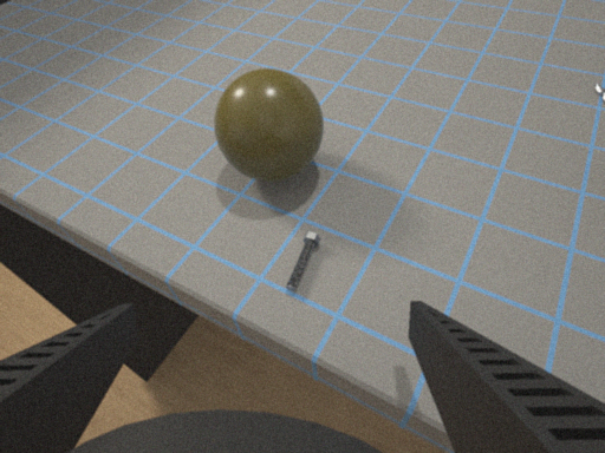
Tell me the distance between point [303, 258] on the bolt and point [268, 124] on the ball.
70 mm

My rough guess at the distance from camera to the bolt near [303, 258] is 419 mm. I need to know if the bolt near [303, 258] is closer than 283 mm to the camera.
Yes

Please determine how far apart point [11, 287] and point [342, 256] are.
1367 mm

